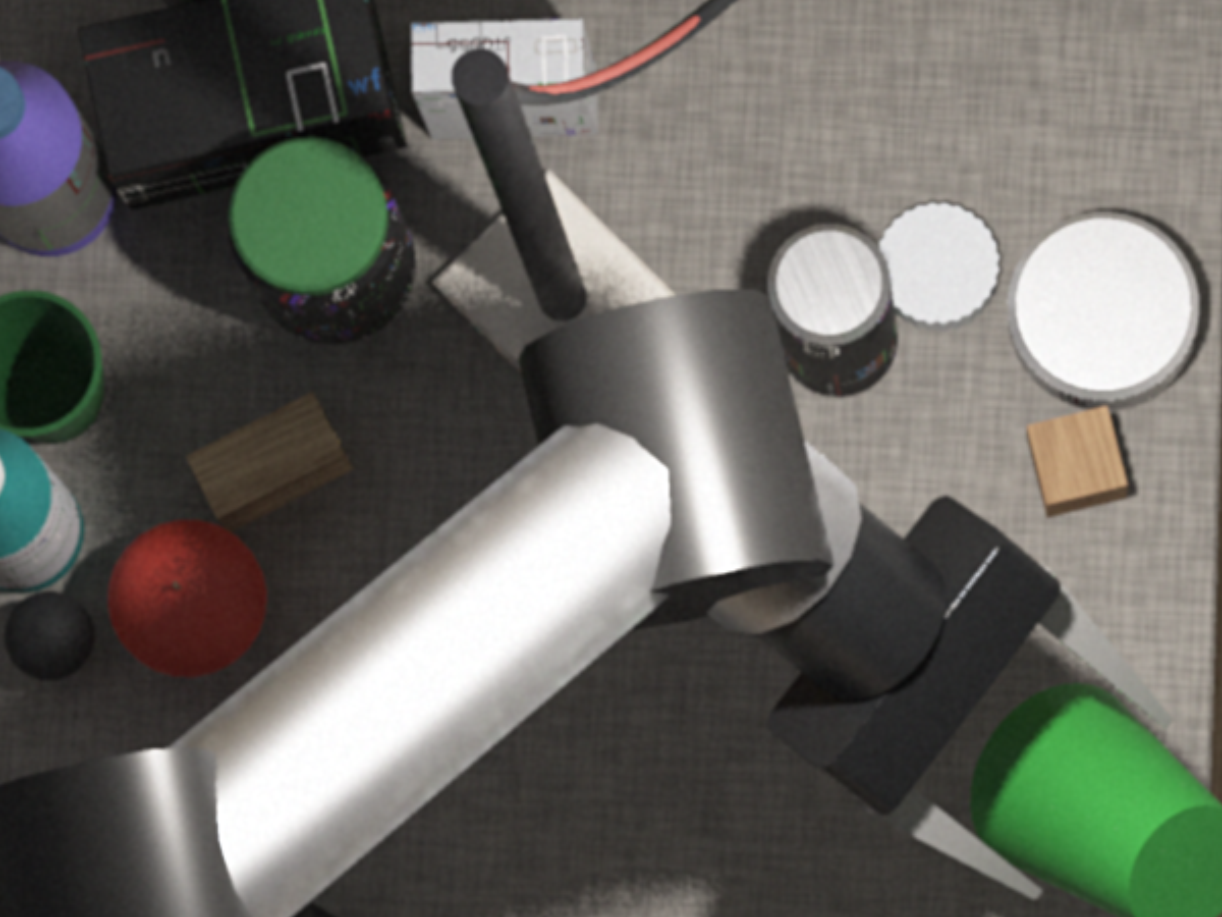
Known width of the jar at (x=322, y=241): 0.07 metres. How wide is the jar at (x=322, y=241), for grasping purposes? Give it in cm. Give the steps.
Actual size = 7.0 cm, as given
So the width is 7.0 cm.
